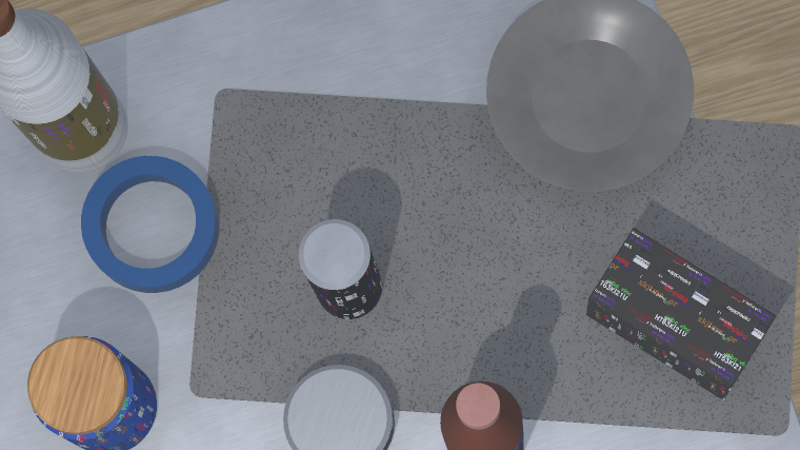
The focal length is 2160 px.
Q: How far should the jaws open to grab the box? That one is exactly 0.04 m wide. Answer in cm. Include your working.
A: True span = 4.0 cm (from the question)
Answer: 4.0 cm
